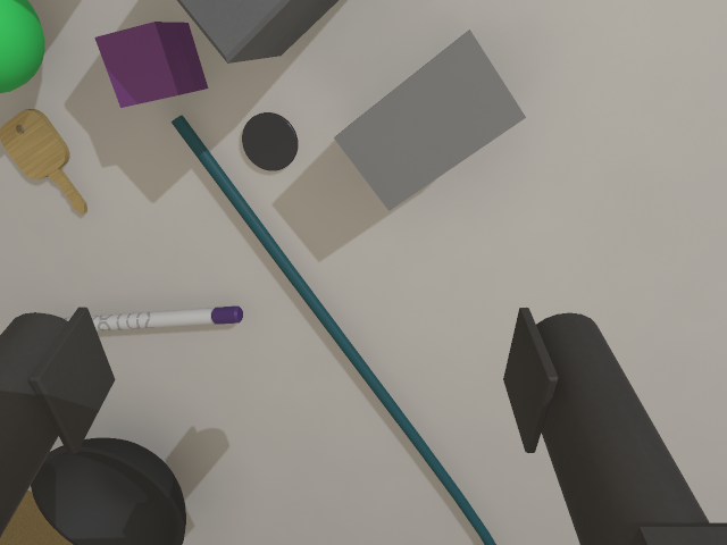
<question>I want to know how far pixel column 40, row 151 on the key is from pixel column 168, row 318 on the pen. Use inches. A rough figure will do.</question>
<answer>4 inches</answer>
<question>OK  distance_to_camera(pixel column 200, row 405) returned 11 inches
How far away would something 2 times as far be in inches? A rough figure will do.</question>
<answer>22 inches</answer>
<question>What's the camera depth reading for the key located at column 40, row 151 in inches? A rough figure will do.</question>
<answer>9 inches</answer>
